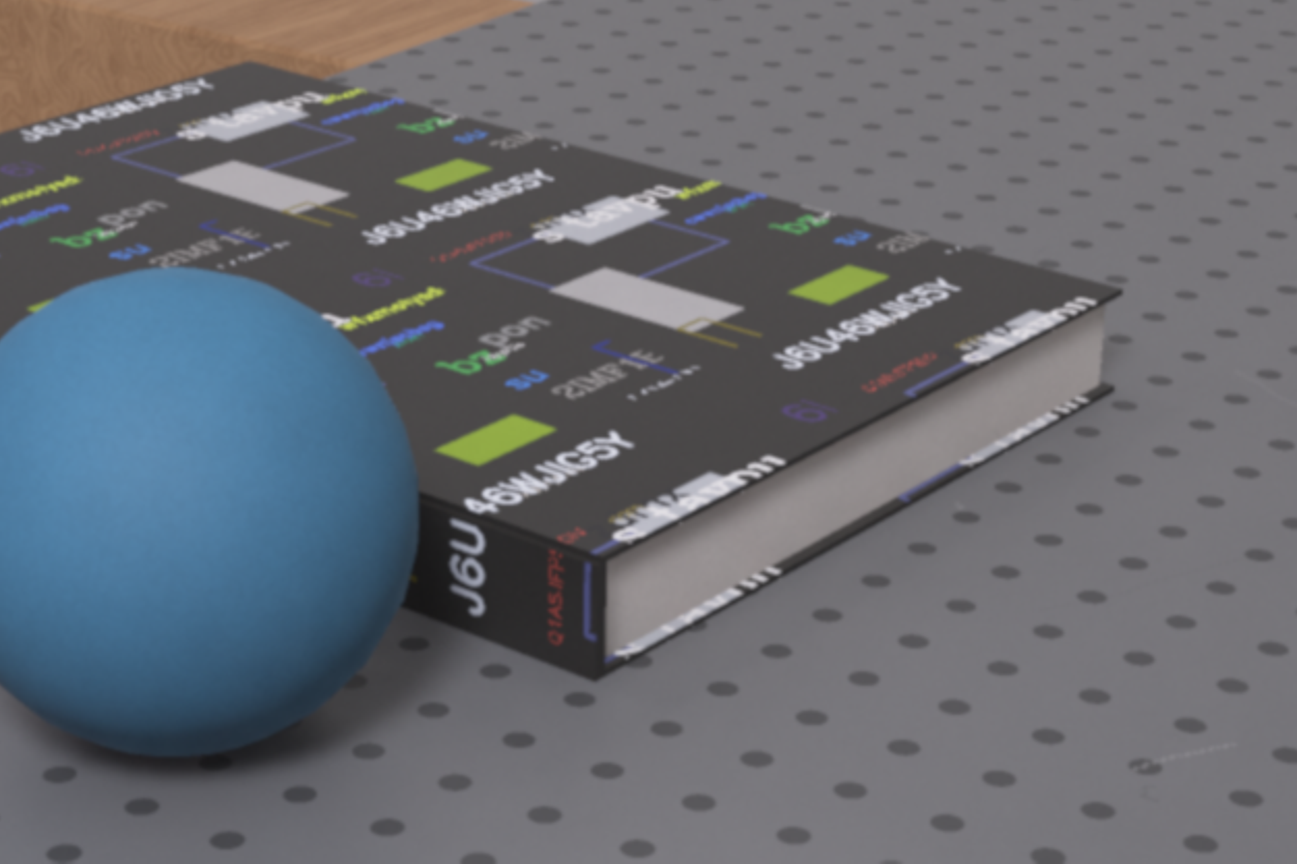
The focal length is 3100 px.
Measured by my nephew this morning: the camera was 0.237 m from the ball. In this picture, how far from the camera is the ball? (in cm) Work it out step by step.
Depth = 23.7 cm (given)
Answer: 23.7 cm
